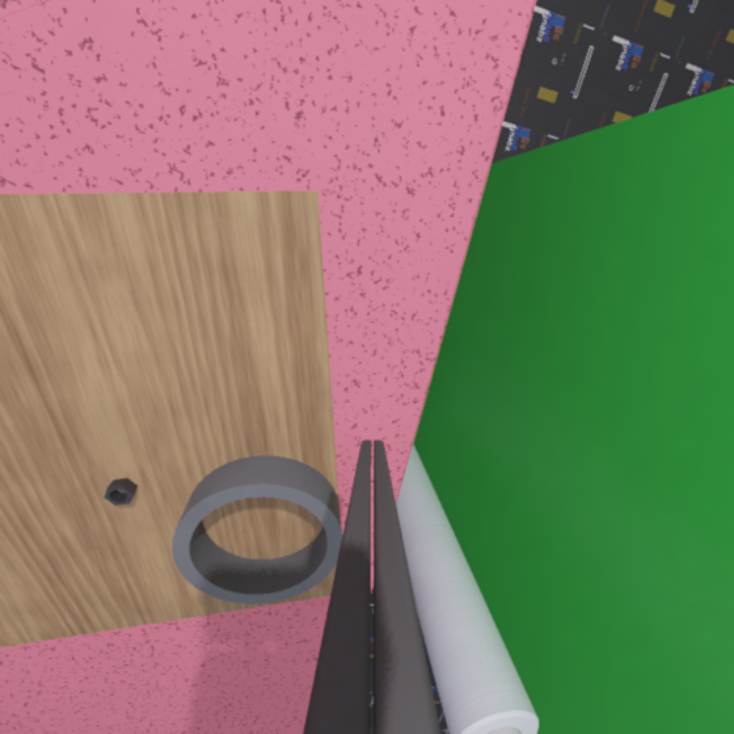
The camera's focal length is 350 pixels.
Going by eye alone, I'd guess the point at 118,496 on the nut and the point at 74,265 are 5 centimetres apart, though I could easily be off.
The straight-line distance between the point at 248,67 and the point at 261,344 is 11.3 centimetres.
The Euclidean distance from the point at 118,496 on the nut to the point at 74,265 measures 12.6 centimetres.
